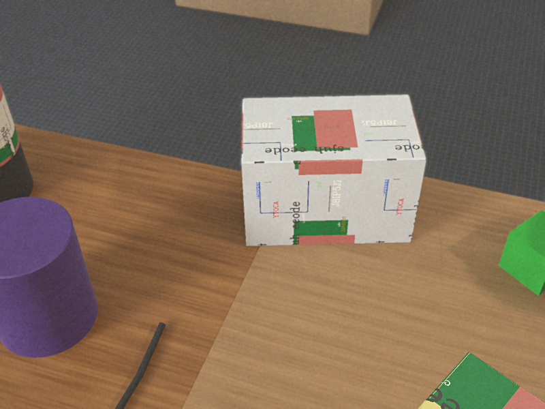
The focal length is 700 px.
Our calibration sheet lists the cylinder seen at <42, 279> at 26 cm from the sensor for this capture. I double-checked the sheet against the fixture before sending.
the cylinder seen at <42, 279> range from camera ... 26 cm
